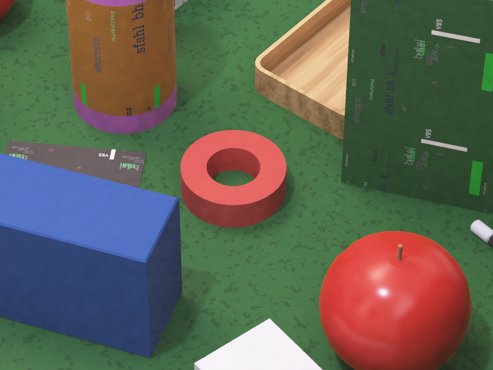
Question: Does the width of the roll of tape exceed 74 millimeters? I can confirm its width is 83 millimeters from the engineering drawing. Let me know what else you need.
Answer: Yes

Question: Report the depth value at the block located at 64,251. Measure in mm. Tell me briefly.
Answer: In camera coordinates, the block located at 64,251 has a depth of 1412 millimeters.

